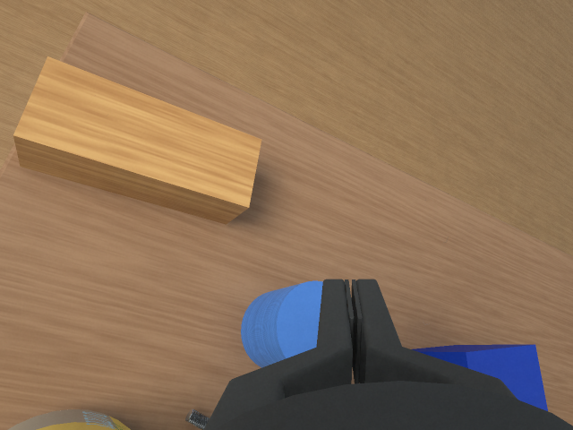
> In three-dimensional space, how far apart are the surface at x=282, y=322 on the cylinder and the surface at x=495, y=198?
It's about 1761 millimetres.
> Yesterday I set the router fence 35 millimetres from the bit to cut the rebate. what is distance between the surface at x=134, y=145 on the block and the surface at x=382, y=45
It comes to 1638 millimetres.
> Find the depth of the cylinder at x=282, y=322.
191 millimetres.
